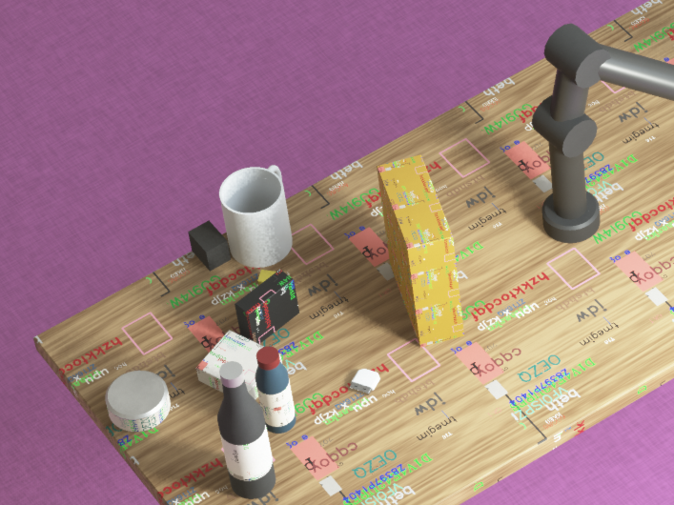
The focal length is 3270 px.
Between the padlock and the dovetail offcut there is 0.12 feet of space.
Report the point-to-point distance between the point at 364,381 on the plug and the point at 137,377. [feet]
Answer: around 1 foot
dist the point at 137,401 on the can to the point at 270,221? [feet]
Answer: around 1.1 feet
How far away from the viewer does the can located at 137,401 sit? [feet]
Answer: around 14.4 feet
